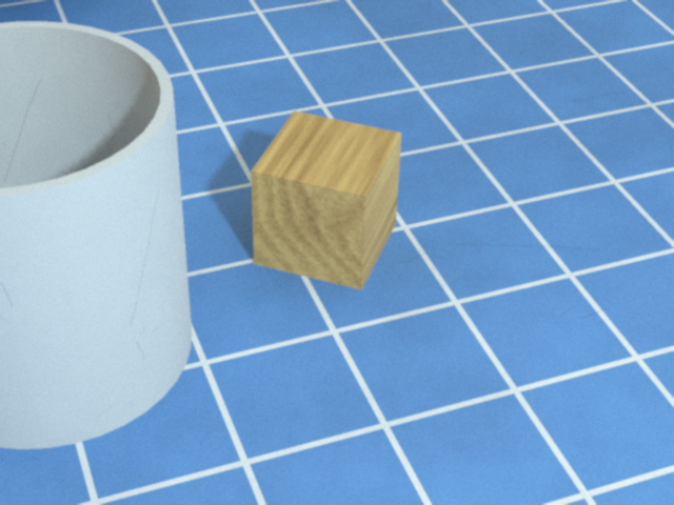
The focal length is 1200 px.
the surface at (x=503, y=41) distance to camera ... 19 inches
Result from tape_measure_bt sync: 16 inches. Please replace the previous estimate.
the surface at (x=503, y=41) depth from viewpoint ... 16 inches
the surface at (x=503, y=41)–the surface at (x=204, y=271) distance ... 6.1 inches
